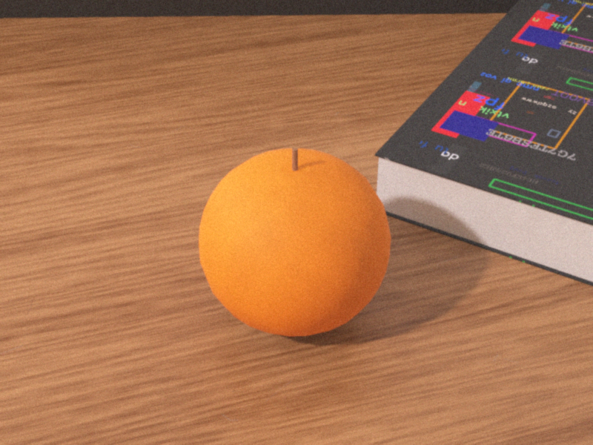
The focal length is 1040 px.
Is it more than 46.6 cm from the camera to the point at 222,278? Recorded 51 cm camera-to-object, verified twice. yes
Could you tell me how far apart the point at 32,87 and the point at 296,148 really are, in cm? 31.8 cm
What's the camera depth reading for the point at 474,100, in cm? 66 cm
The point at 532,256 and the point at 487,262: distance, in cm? 2.6 cm
